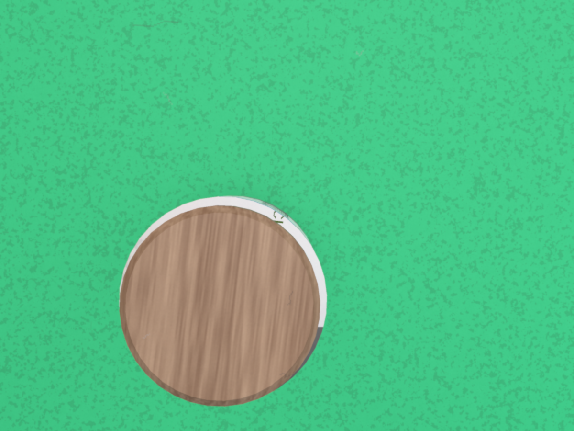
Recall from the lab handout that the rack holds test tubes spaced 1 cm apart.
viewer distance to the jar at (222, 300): 34 cm
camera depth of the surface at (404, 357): 46 cm
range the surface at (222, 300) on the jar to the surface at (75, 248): 13 cm
